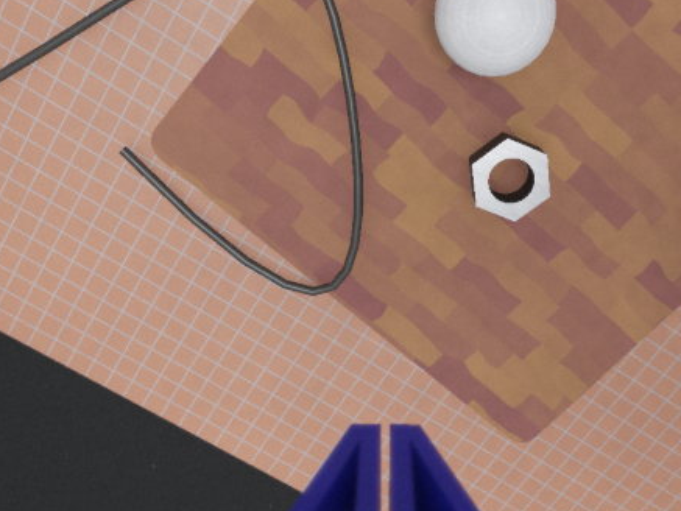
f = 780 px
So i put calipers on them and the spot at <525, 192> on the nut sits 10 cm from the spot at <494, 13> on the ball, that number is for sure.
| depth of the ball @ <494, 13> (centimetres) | 32 |
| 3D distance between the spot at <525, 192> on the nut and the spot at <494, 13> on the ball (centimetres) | 10 |
